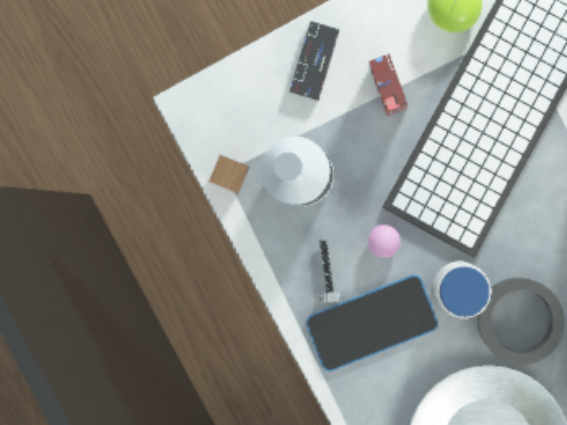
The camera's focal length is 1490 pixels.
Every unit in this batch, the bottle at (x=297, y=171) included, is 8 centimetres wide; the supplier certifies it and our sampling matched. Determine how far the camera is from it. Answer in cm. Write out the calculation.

True size = 8.0 cm (from the question)
Opposite edges: (261, 170), (333, 170)
Size in pixels = 333 - 261 = 72 px
Distance from the camera = focal length * true size / size in pixels = 1490 * 8.0 / 72 = 165.6 cm
